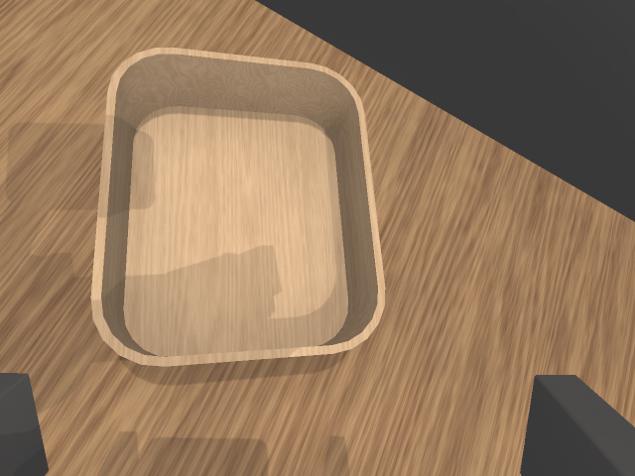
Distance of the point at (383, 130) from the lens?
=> I'd estimate 30.9 centimeters.
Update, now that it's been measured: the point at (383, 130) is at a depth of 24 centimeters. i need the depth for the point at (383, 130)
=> From what you told me, 24 centimeters.
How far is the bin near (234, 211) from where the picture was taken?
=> 20.1 centimeters.
